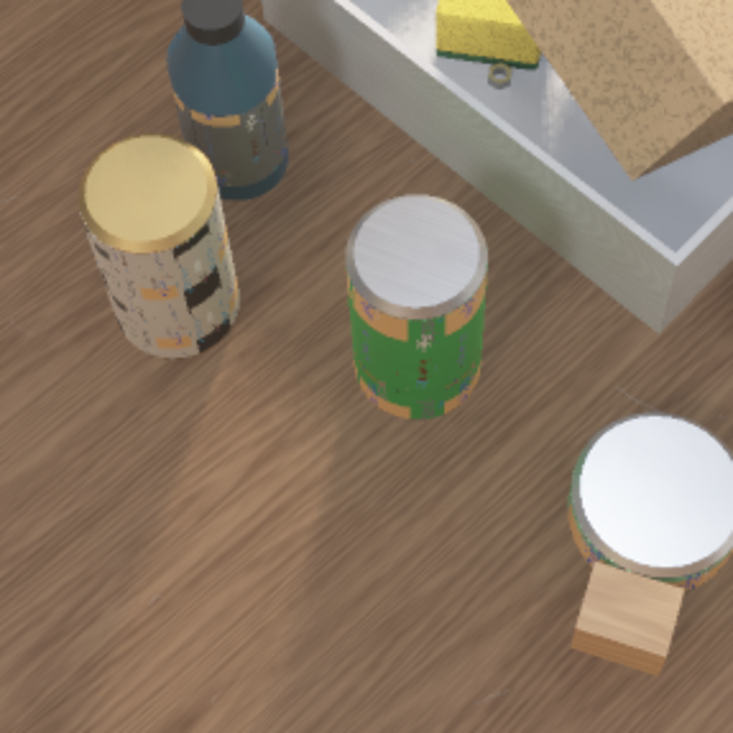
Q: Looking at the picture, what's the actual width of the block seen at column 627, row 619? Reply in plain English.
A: Around 42 mm, I'd say.
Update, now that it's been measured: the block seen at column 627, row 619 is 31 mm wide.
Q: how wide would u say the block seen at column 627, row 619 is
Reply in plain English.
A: The answer is 31 mm.
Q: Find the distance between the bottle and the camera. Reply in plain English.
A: 637 mm from the camera.
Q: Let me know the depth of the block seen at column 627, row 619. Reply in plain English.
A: The depth is 589 mm.
